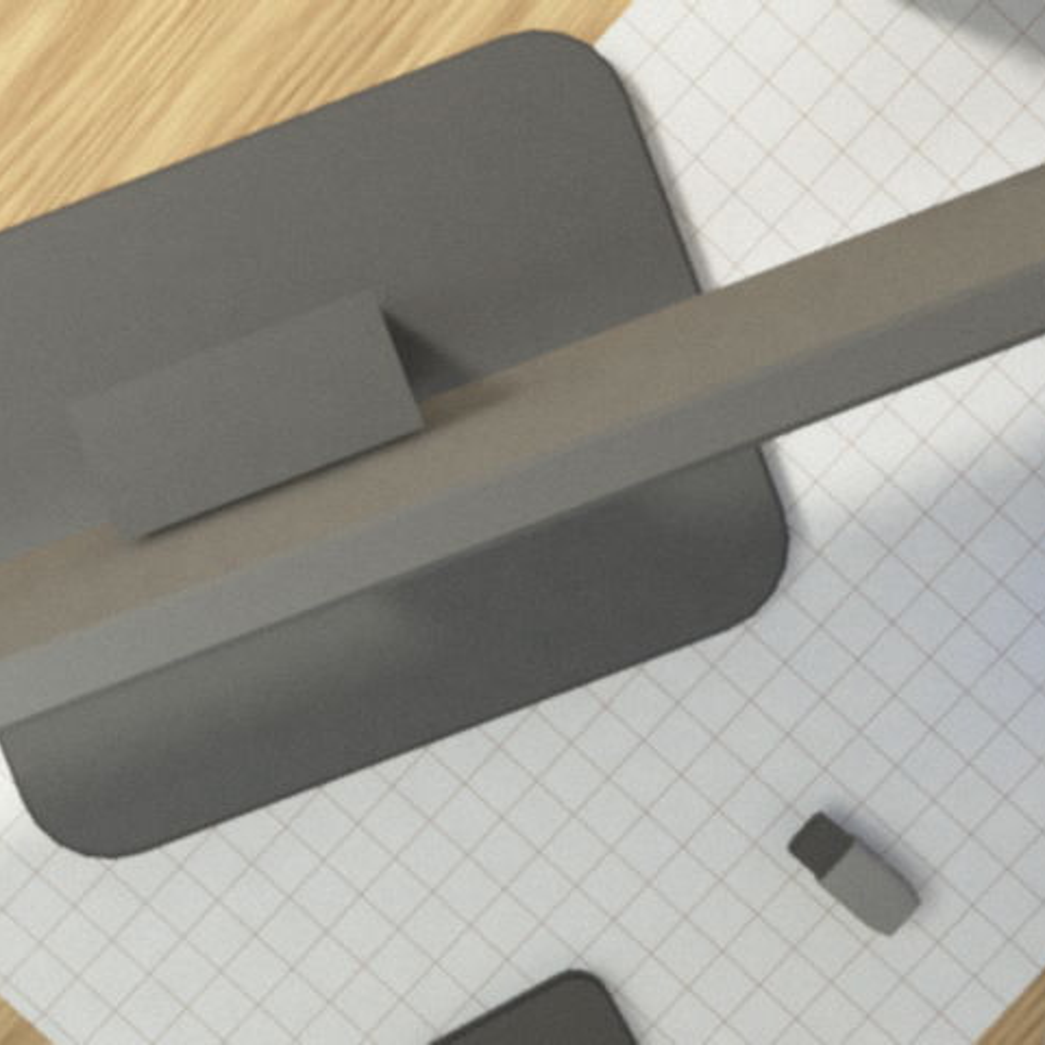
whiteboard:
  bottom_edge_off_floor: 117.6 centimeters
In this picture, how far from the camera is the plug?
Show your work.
Actual span ≈ 1.6 cm
Edges: (835, 895), (873, 851)
Apparent span = √((873 − 835)² + (895 − 851)²) = 58 px
Focal length ≈ 2750 px
Distance from the camera = focal length × actual span / apparent span = 2750 × 1.6 / 58 = 75.9 cm
